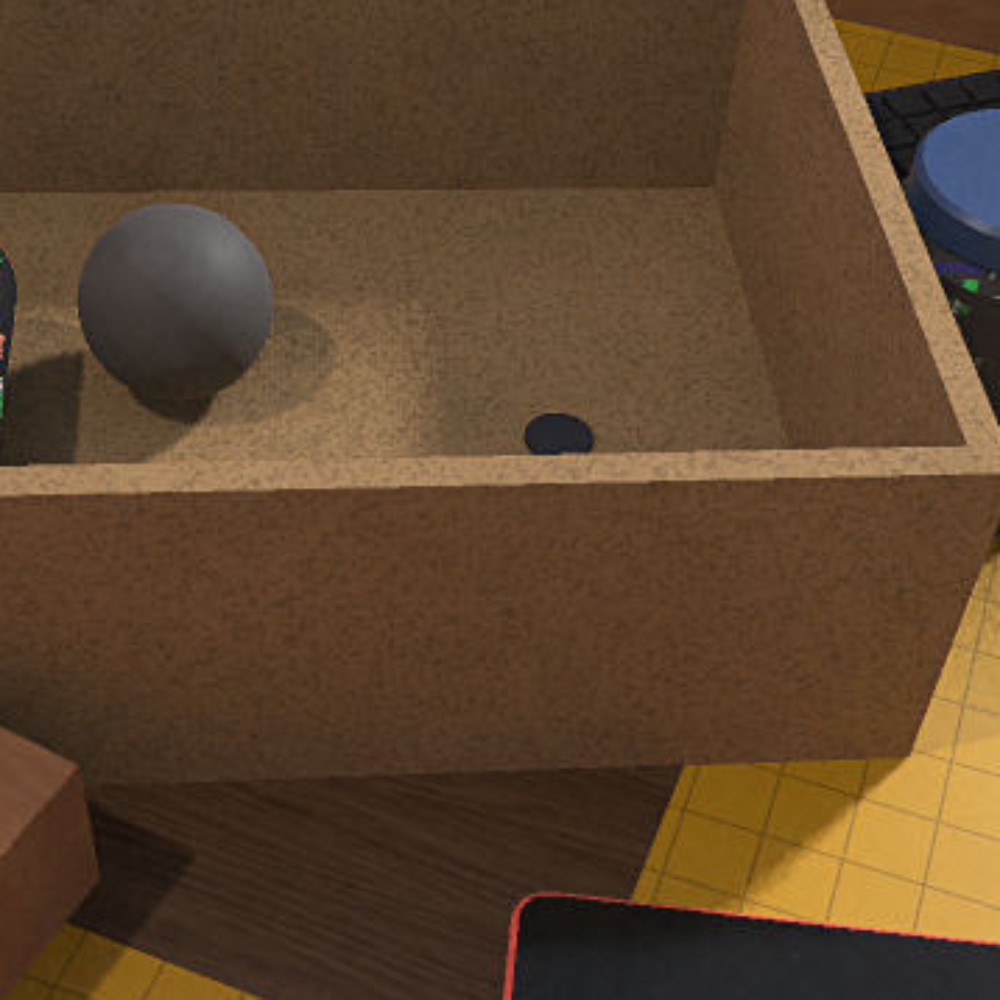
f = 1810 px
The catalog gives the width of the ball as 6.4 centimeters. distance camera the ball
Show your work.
Real size = 6.4 cm (your figure)
Endpoints: (79, 301), (272, 301)
Size in pixels = 272 - 79 = 193 px
Depth = focal length · real size / size in pixels = 1810 · 6.4 / 193 = 60.0 cm
